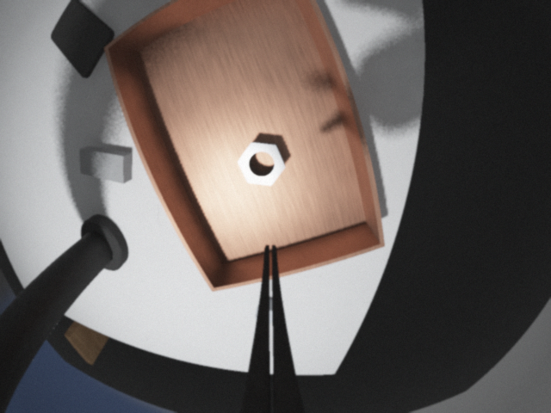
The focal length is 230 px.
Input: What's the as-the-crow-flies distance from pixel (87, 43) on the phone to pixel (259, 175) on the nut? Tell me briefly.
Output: roughly 11.4 in
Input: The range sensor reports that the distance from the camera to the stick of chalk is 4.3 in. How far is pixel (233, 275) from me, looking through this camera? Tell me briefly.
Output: 9.7 in or so.
